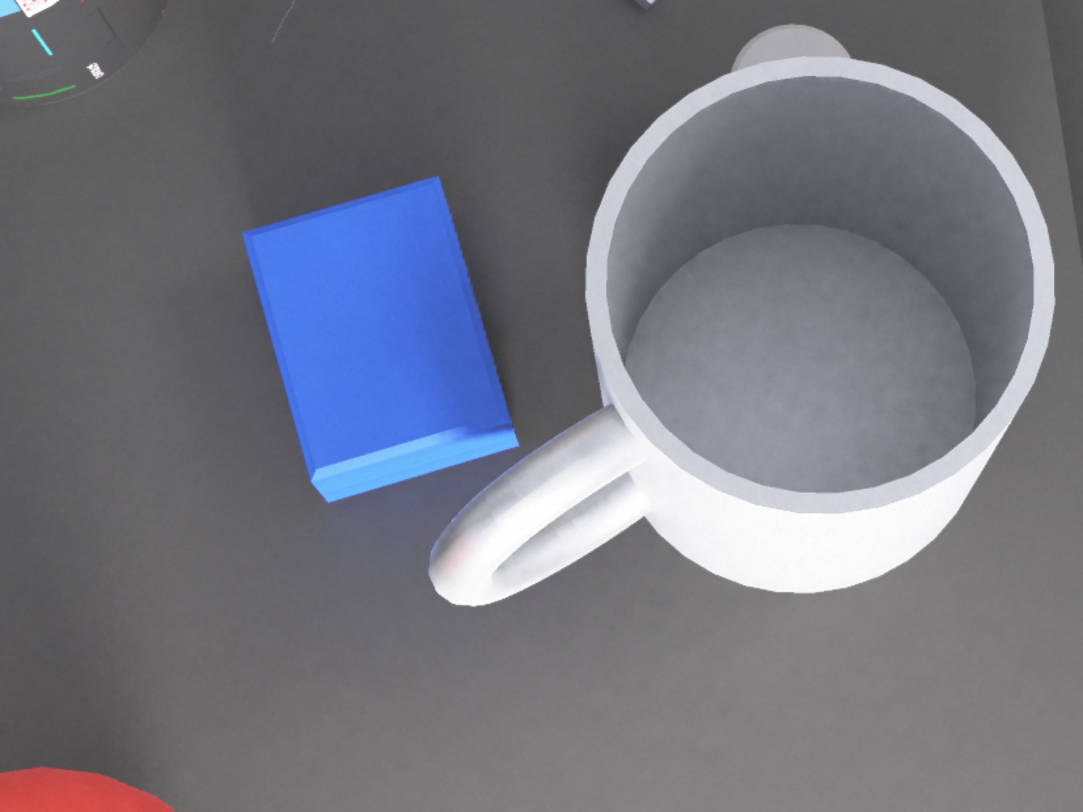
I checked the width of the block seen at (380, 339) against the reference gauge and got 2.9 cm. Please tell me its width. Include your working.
True size ≈ 2.9 cm (from the question)
No estimate is needed, so the answer is 2.9 cm.
